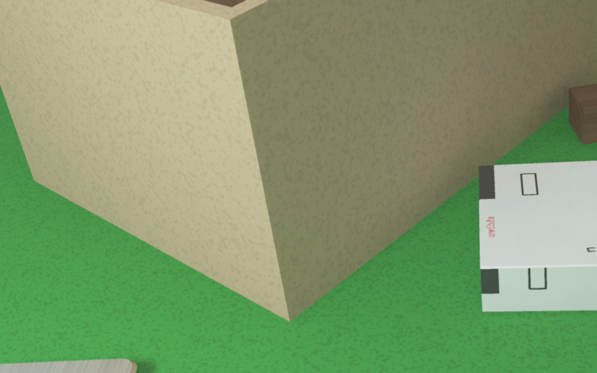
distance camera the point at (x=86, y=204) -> Approx. 0.606 m.
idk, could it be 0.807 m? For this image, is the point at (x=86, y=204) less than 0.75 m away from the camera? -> Yes.
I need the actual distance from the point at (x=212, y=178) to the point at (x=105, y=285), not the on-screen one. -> Approx. 0.113 m.
